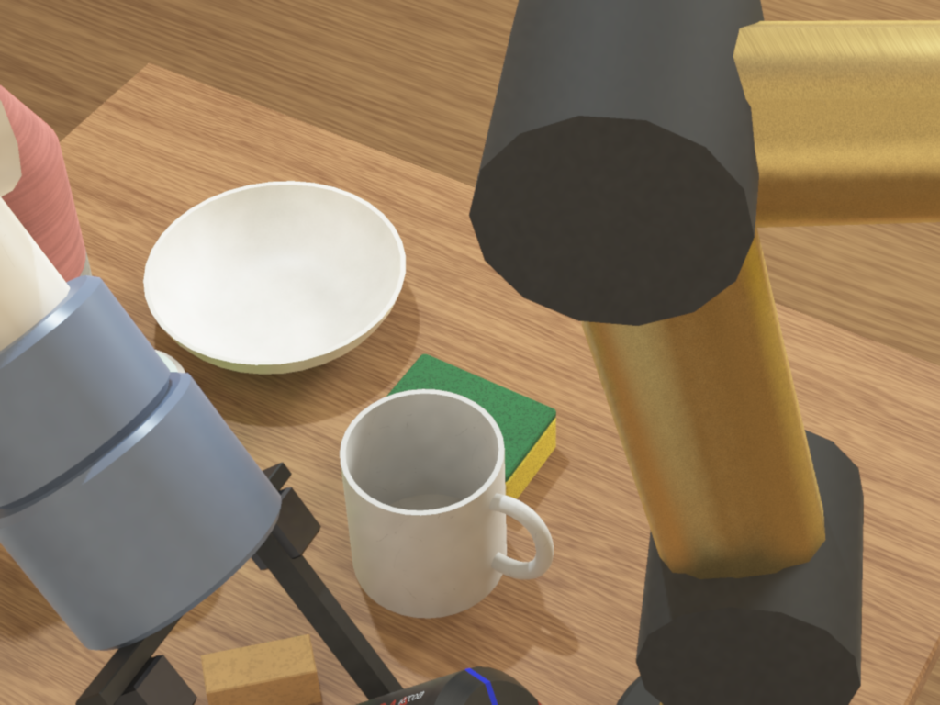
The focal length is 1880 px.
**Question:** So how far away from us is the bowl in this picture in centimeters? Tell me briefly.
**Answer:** The depth is 127 cm.

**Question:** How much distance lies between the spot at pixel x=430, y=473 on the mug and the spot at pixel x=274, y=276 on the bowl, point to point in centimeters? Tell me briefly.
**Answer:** Around 22 cm.

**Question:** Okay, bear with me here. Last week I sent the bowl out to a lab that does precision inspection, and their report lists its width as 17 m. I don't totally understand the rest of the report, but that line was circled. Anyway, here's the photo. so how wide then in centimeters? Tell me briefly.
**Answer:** Roughly 17 cm. The 17 m figure must have the wrong number or unit.

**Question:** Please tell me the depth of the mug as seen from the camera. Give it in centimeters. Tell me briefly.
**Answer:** 113 cm, roughly.

